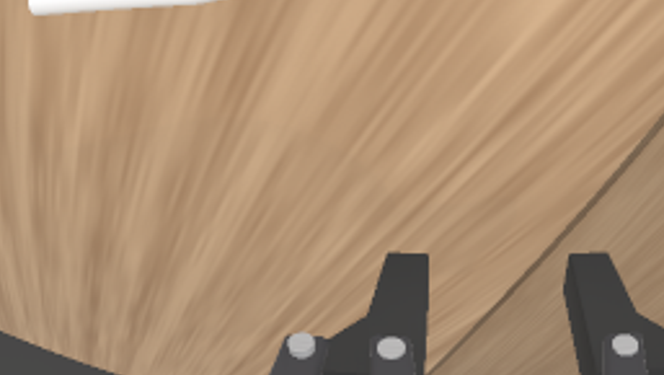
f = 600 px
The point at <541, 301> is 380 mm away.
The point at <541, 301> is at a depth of 380 mm.
